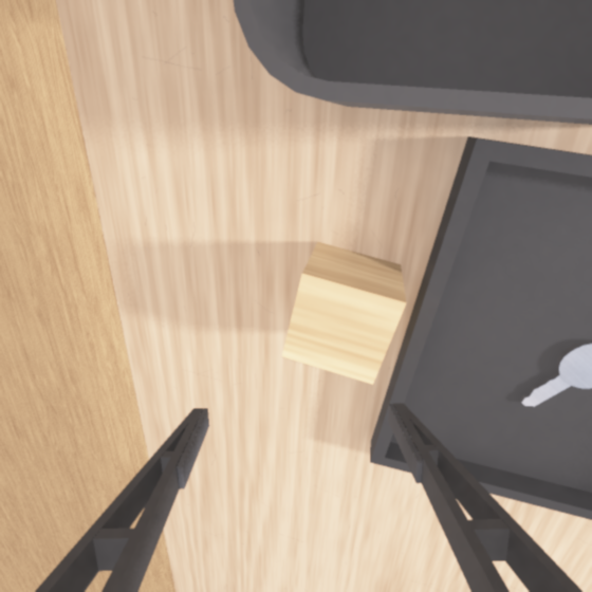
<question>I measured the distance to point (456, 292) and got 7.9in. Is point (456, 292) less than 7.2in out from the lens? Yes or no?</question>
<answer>No.</answer>
